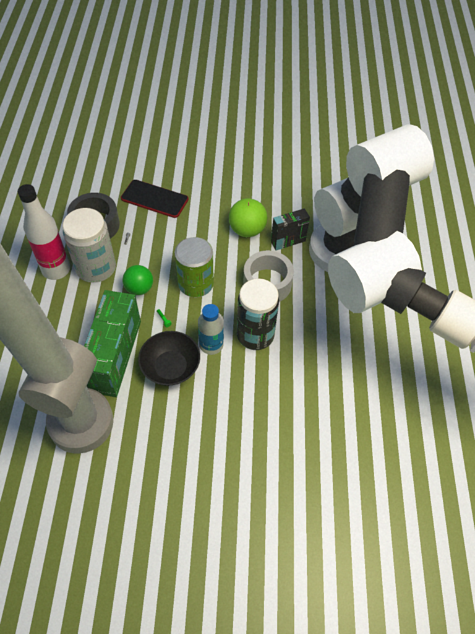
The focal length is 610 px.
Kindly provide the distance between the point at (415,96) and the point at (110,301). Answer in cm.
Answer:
Approx. 102.1 centimeters
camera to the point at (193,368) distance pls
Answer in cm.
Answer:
Approx. 114.3 centimeters
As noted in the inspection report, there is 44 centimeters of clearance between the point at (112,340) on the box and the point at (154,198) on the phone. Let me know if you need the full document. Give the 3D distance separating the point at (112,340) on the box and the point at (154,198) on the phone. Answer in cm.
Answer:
44 centimeters
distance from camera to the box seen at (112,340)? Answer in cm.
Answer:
Approx. 109.2 centimeters
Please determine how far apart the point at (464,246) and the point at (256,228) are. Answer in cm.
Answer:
Approx. 46.2 centimeters
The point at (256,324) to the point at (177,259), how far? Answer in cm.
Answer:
Approx. 20.8 centimeters
